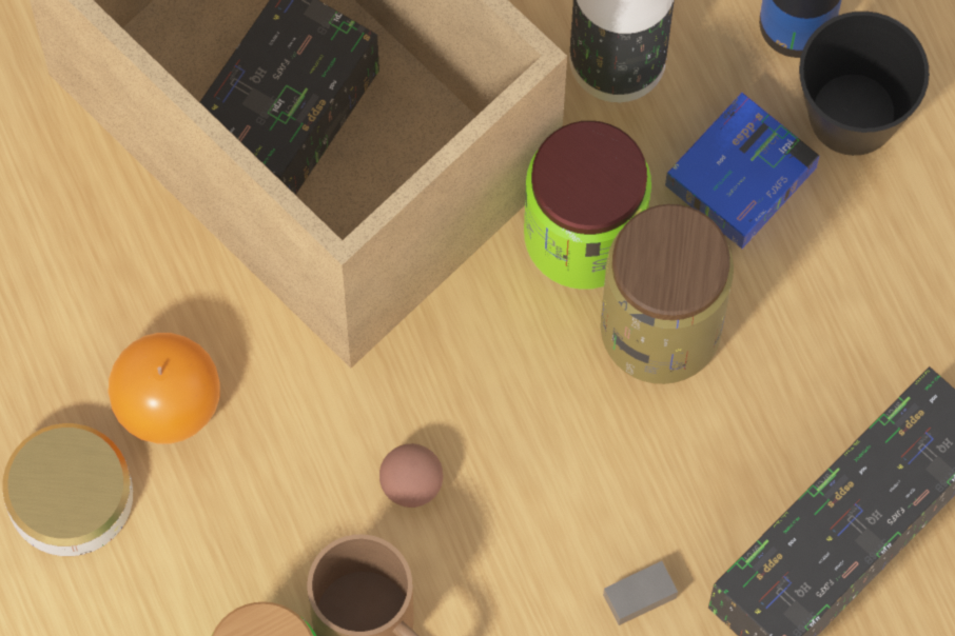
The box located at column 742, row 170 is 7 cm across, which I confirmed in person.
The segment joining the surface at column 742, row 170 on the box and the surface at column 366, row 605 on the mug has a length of 33 cm.
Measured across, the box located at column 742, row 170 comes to 7 cm.
